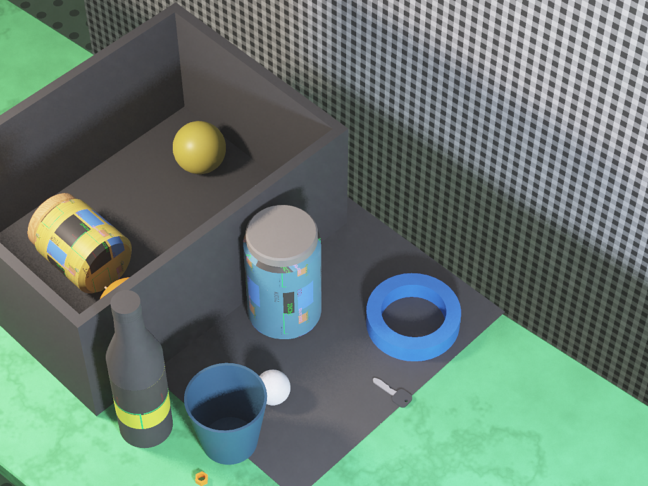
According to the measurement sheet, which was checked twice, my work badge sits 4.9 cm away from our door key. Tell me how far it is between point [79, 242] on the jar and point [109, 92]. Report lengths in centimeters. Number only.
21
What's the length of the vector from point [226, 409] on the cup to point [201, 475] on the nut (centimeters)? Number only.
8
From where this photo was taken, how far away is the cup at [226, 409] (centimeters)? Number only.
176
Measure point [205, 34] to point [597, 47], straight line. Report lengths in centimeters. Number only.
48
